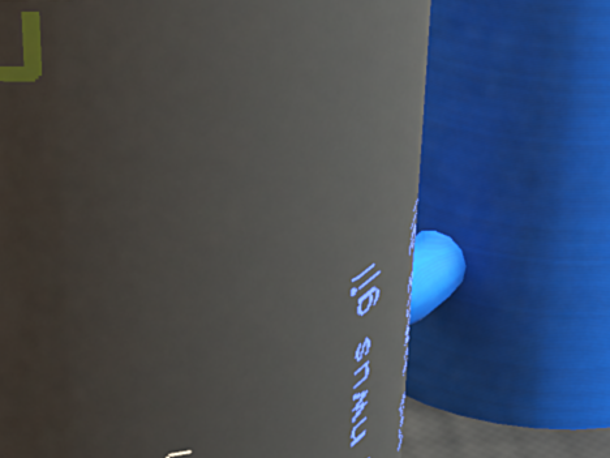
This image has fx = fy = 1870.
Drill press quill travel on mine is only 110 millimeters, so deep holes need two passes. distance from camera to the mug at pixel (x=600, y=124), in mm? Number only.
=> 271
